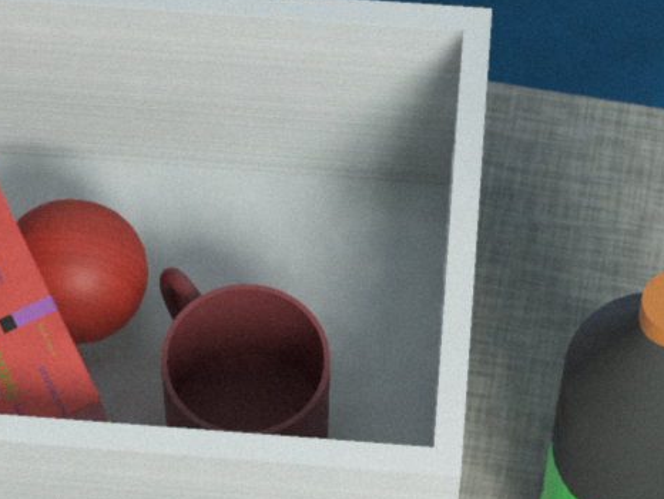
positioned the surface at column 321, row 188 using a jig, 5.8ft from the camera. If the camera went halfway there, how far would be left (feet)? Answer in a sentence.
Going by the figure you gave, it's 2.9ft.
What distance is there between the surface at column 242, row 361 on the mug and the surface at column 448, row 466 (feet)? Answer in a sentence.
The distance from the surface at column 242, row 361 on the mug to the surface at column 448, row 466 is 0.7ft.
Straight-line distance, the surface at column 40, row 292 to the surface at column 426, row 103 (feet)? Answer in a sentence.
Going straight from the surface at column 40, row 292 to the surface at column 426, row 103 covers 0.8ft.
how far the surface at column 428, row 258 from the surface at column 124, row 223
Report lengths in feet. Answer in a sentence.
A string stretched from the surface at column 428, row 258 to the surface at column 124, row 223 would measure 0.5ft.
